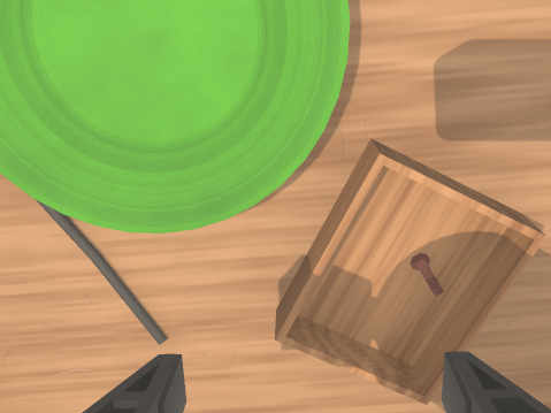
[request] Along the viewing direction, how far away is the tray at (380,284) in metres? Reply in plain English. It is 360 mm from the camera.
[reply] 0.36 meters.
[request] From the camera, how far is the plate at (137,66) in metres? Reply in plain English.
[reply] 0.317 meters from the camera.
